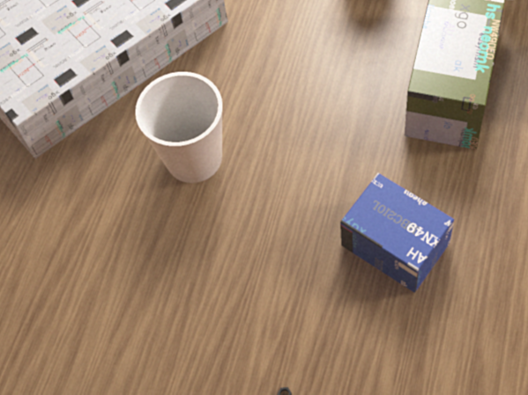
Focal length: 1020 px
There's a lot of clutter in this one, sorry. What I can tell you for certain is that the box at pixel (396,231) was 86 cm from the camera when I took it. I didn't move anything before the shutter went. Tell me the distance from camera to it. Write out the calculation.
Depth = 86.0 cm (as stated)
No estimate is needed, so the answer is 86.0 cm.
